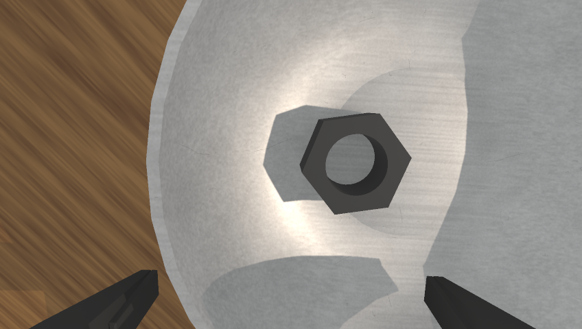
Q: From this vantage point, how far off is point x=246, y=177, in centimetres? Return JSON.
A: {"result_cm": 11.9}
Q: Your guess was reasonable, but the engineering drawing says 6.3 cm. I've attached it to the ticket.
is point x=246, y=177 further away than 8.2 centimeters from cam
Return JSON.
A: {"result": false}
